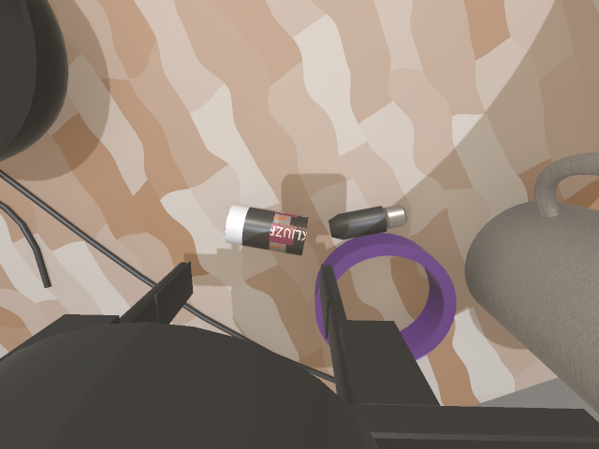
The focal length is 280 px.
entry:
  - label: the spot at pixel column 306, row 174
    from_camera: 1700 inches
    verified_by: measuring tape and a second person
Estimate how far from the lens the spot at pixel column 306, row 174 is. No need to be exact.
1700 inches can't be right. It looks like about 7 inches.
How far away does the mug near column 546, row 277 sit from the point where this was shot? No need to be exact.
approximately 5 inches
